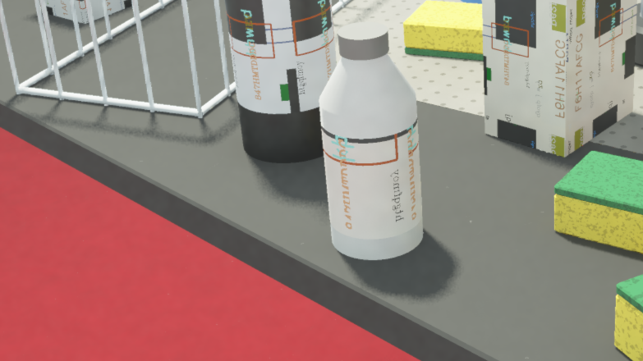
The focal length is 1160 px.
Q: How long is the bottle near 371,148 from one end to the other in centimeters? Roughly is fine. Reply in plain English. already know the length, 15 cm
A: The true length of the bottle near 371,148, not its pixel size, is 15 cm.
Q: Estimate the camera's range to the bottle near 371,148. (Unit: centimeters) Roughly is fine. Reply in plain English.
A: Measured from the camera, the bottle near 371,148 is 70 cm away.
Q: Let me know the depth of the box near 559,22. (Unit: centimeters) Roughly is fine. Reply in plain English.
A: The depth of the box near 559,22 is 80 cm.
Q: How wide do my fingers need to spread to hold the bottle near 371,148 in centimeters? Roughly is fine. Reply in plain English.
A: The true width of the bottle near 371,148 is 6 cm.
